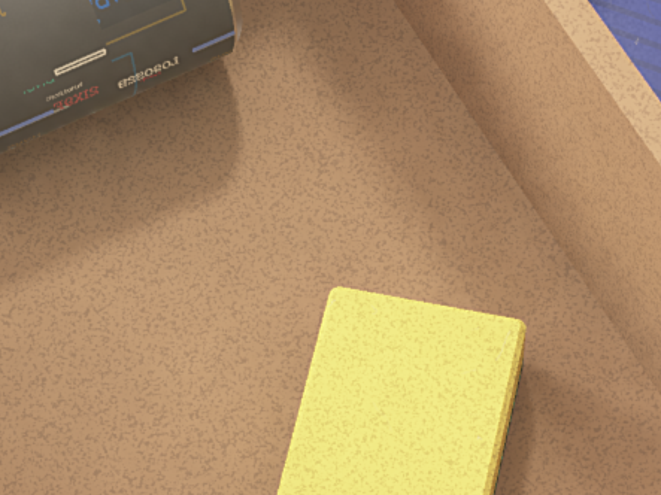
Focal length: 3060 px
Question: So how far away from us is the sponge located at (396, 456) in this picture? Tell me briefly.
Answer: 98.6 centimetres.

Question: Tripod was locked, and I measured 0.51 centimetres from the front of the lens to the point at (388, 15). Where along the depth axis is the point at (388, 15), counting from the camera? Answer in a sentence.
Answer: I think there's been a mix-up: it looks like 111.4 centimetres, not 0.51 centimetres.

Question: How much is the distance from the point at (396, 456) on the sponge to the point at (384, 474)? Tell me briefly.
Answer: Around 0.8 centimetres, point to point.

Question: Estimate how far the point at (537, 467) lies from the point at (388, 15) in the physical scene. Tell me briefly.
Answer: Approximately 19.2 centimetres.

